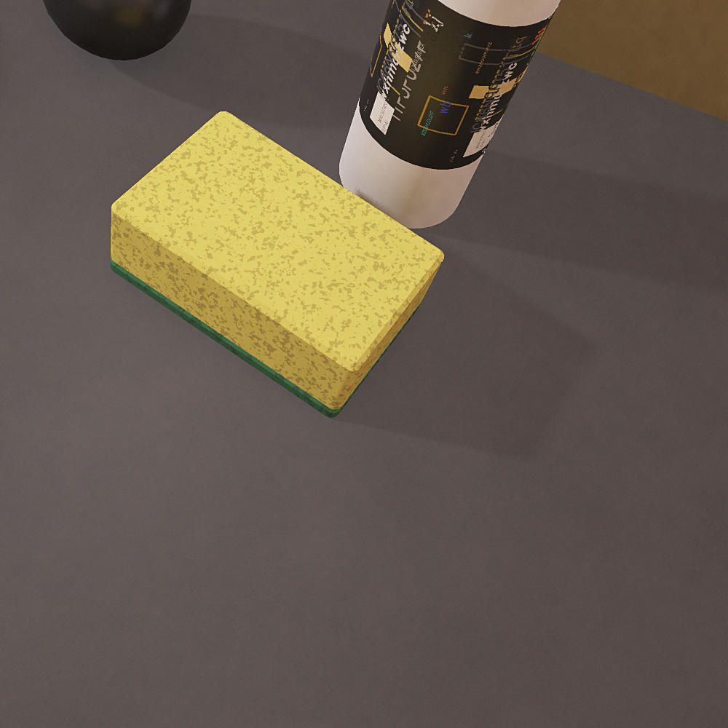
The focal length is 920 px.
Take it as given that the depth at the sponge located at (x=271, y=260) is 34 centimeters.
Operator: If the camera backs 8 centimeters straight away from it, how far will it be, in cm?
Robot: That comes to 42 centimeters.
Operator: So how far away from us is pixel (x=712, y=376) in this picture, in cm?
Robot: 41.6 centimeters from the camera.
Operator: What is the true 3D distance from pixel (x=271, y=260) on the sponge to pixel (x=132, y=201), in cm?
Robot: Straight line: 5.5 centimeters.
